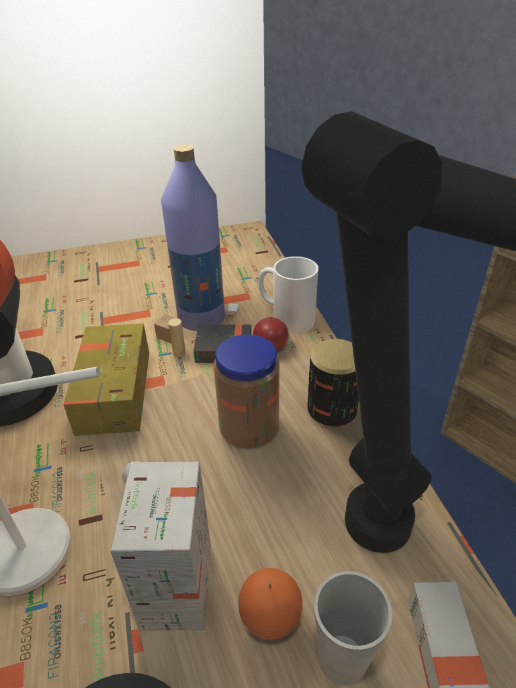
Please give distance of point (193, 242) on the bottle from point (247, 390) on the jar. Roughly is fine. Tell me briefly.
Somewhere around 30 cm.

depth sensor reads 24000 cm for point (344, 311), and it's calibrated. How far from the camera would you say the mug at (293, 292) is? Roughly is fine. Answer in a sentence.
I'd estimate 89 cm.

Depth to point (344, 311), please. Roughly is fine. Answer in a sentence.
24000 cm can't be right. It looks like about 260 cm.

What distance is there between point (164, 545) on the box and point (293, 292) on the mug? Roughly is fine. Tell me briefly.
Just about 52 cm.

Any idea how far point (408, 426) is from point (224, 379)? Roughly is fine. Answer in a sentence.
The distance is about 25 cm.

